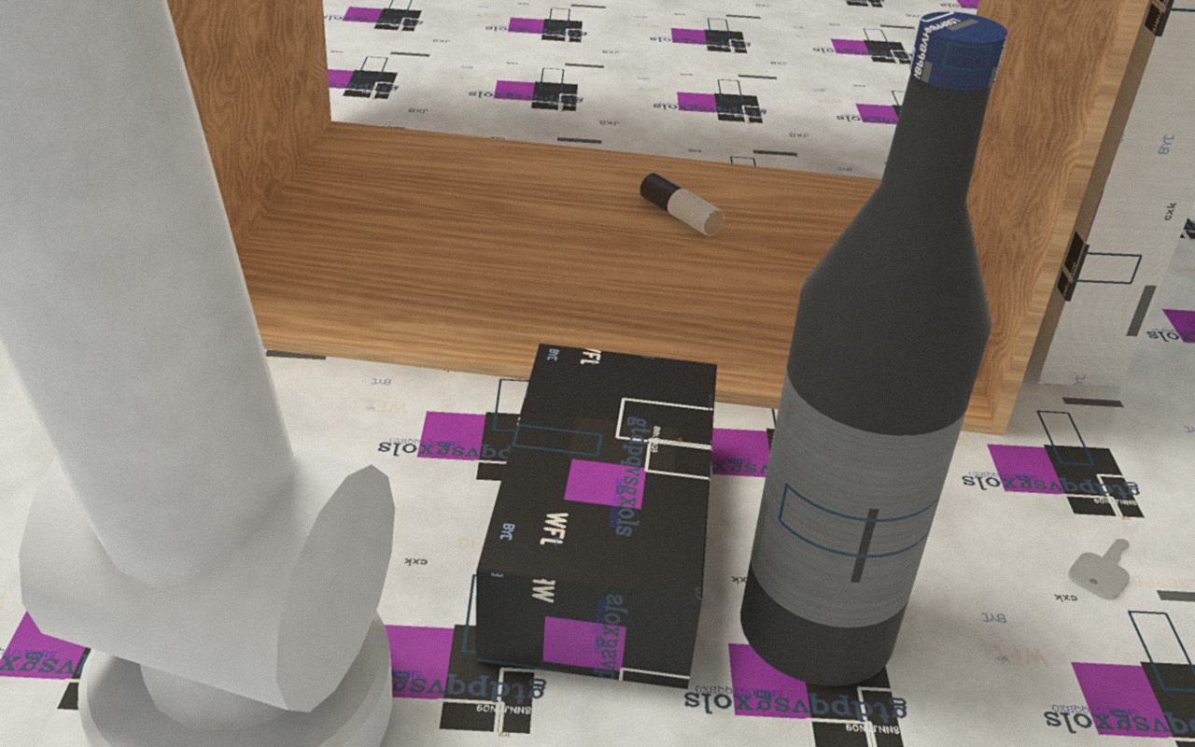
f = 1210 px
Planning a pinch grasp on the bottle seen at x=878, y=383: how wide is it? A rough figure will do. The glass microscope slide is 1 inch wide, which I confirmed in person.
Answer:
About 3 inches.
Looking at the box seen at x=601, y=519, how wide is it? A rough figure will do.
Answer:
About 4 inches.
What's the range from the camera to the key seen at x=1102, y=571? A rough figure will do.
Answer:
About 25 inches.
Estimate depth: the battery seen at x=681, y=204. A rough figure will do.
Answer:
About 35 inches.
